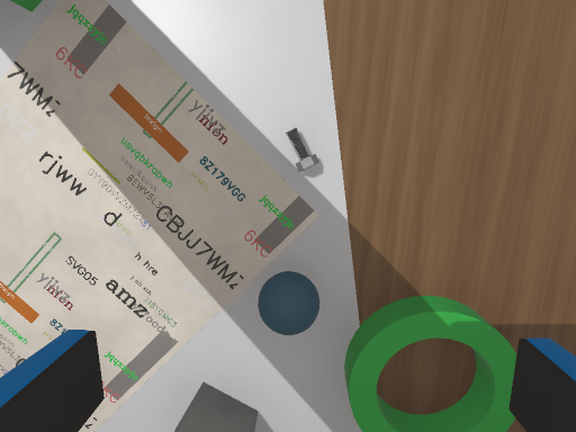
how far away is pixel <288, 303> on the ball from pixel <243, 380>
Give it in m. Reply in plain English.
Estimated: 0.096 m.
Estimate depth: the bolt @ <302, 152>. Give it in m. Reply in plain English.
0.209 m from the camera.
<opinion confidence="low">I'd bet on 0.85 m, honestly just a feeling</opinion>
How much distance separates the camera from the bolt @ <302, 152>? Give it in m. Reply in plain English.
0.209 m, roughly.
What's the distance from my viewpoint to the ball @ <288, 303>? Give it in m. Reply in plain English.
Somewhere near 0.196 m.
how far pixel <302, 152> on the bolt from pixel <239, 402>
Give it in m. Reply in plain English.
About 0.19 m apart.
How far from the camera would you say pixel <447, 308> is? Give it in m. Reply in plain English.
Maybe 0.212 m.
